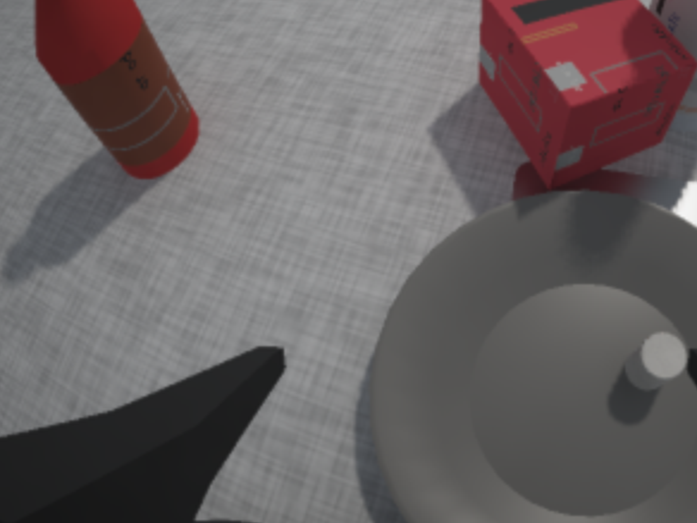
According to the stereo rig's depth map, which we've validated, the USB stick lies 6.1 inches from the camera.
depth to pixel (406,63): 12.6 inches
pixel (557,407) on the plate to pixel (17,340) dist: 11.9 inches
